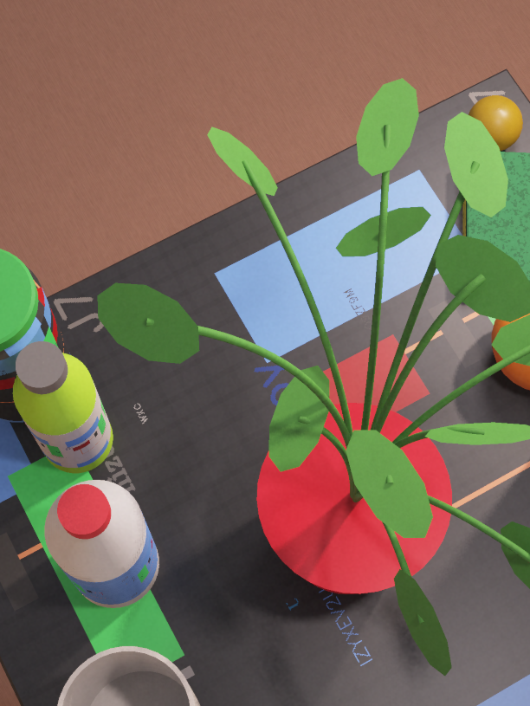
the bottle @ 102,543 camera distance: 799 millimetres
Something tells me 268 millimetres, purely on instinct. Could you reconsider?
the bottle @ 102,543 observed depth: 799 millimetres
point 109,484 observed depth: 831 millimetres
